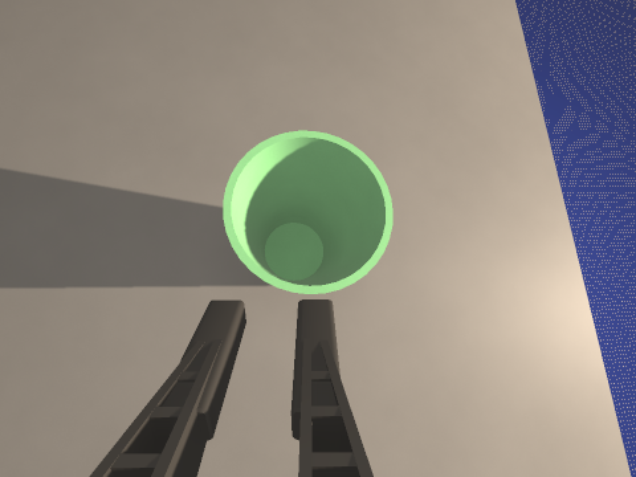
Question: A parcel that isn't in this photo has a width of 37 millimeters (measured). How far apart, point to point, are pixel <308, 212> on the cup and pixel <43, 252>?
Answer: That's roughly 167 millimeters.

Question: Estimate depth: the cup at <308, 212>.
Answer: It's about 191 millimeters away.

